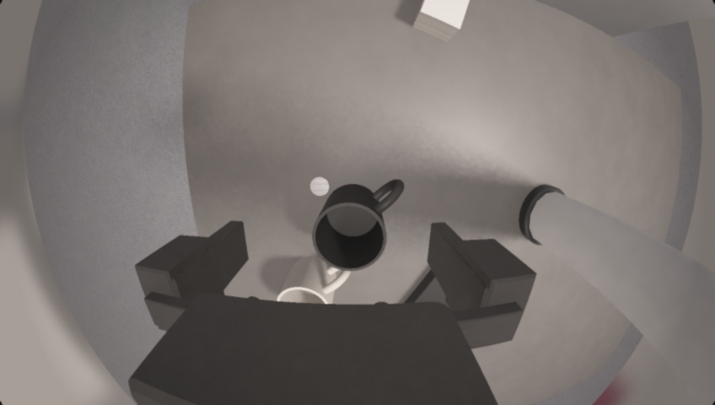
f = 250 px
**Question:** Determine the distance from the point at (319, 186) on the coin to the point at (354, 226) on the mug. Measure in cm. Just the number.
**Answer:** 6.7

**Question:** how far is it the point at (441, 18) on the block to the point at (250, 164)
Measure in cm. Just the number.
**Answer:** 28.7

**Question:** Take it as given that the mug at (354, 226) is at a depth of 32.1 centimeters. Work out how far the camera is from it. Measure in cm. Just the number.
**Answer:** 32.1

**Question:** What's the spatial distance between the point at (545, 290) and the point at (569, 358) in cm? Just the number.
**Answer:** 35.1

